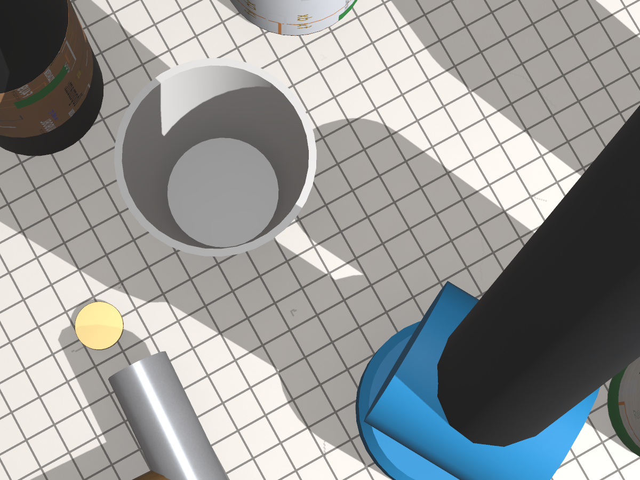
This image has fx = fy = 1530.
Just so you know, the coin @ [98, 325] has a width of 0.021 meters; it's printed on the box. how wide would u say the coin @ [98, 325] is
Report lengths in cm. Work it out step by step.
True size = 2.1 cm, as given
No estimate is needed, so the answer is 2.1 cm.
